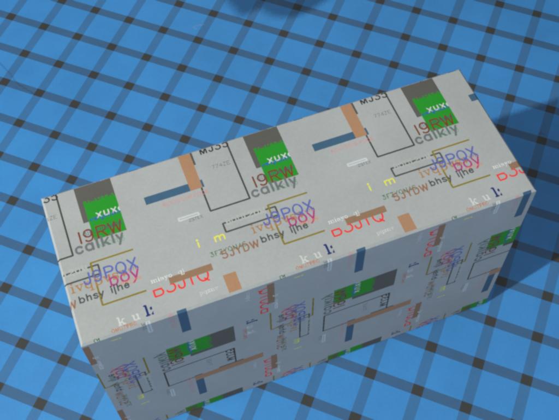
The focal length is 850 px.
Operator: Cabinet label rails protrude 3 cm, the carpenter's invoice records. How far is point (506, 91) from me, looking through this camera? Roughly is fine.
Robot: Point (506, 91) sits about 44 cm away.
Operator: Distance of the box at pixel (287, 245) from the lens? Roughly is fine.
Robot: Somewhere near 29 cm.
